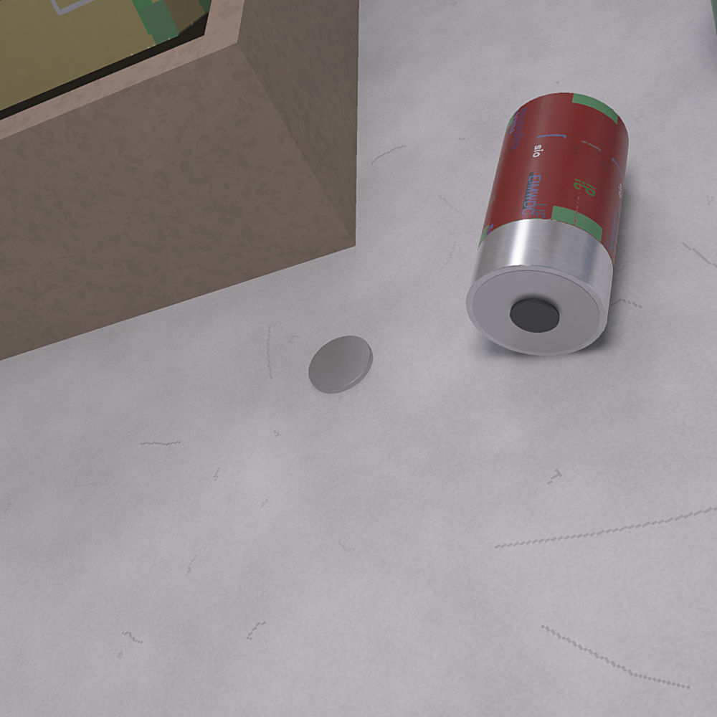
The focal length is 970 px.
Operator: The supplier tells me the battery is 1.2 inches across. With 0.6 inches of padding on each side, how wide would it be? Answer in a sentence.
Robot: Going by the figure you gave, it's 2.4 inches.
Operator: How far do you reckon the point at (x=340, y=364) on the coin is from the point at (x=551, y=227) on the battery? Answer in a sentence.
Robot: The 3D distance between the point at (x=340, y=364) on the coin and the point at (x=551, y=227) on the battery comes to 2.7 inches.
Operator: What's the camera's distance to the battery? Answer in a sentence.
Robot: The battery is at a depth of 8.3 inches.
